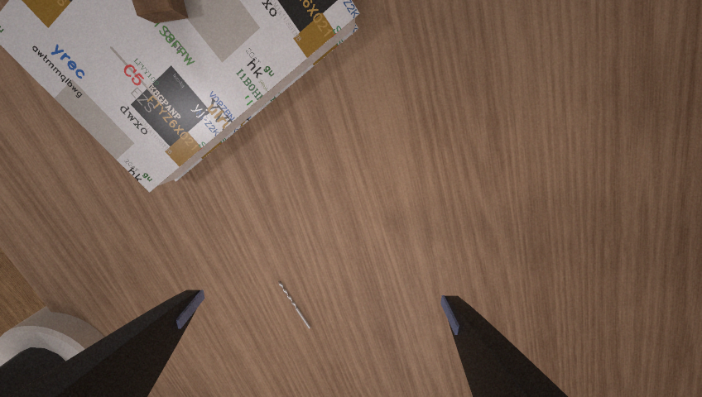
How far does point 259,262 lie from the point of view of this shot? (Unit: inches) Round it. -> Around 9 inches
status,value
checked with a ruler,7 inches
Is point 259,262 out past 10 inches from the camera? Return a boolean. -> False
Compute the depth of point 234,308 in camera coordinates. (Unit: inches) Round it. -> Around 7 inches
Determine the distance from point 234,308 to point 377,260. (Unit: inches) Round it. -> Around 4 inches
